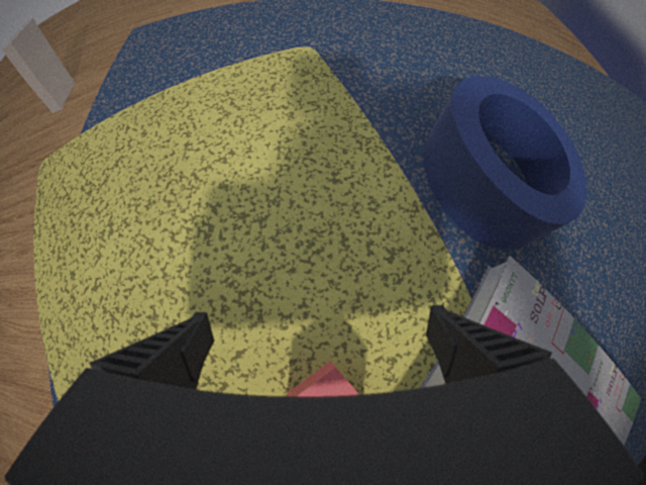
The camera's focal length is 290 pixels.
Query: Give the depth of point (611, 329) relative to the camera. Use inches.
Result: 5.8
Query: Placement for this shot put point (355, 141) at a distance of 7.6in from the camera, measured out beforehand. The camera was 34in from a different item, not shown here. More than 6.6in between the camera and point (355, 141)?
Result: yes
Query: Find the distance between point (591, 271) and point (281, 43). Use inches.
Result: 14.3
